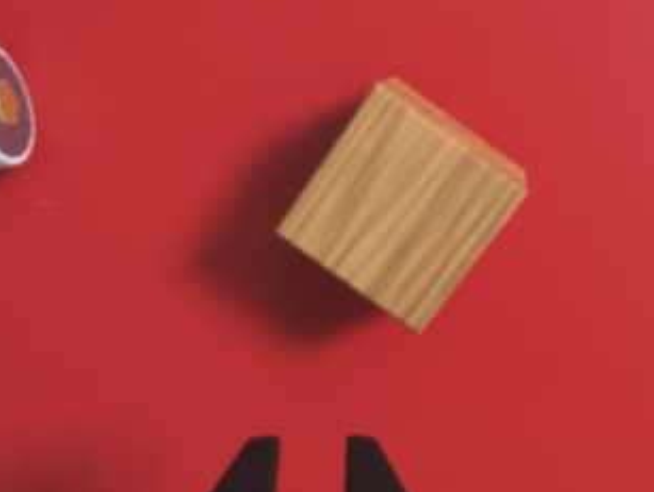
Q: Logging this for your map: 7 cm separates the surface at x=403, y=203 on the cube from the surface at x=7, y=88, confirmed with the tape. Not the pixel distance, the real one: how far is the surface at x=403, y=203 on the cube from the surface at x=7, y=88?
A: Taking depth into account, the surface at x=403, y=203 on the cube and the surface at x=7, y=88 are 7 cm apart.
